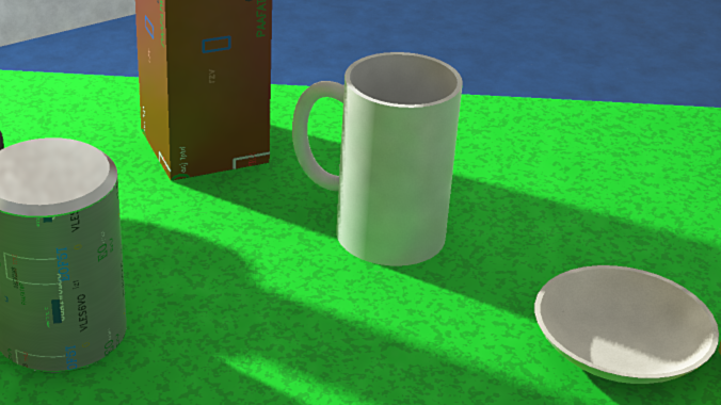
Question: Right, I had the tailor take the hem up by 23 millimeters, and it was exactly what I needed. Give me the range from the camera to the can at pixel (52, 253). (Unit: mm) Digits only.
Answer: 645

